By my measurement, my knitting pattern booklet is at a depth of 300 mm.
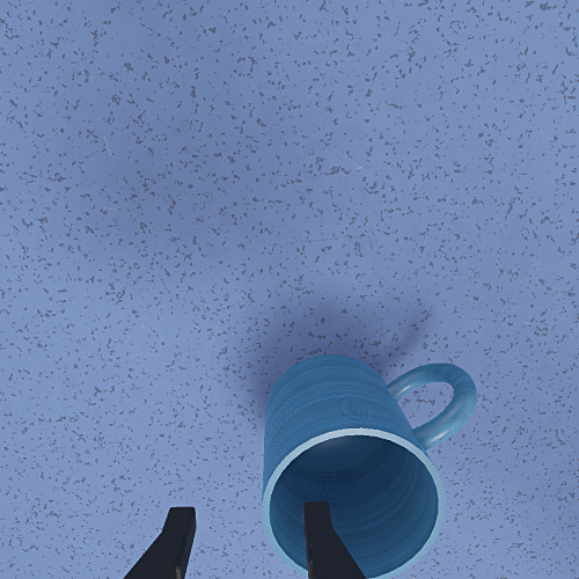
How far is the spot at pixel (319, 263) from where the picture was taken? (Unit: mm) 242 mm
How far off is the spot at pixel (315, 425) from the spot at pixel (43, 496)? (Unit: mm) 199 mm
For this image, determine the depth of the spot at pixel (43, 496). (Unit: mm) 269 mm
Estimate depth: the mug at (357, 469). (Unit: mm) 264 mm
